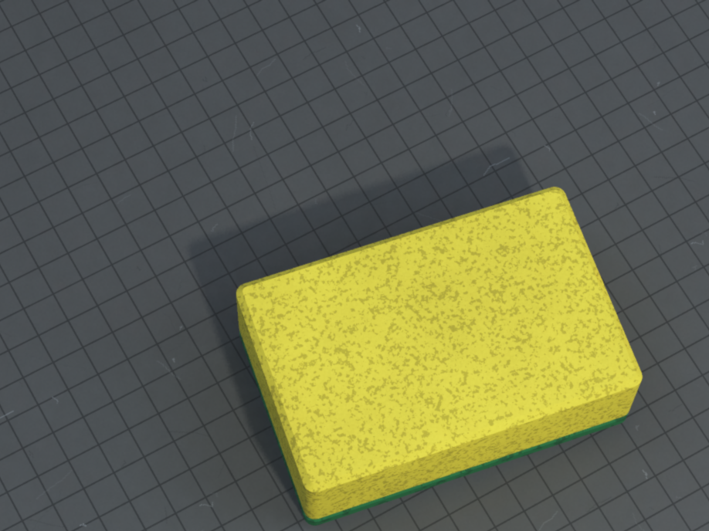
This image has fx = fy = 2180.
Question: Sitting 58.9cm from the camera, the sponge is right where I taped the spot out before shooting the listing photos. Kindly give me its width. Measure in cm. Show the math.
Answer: Depth = 58.9 cm (given)
Endpoints: (400, 235), (479, 470)
Size in pixels = √((479 − 400)² + (470 − 235)²) = 248 px
Real size = depth × size in pixels ÷ focal length = 58.9 × 248 ÷ 2180 = 6.7 cm
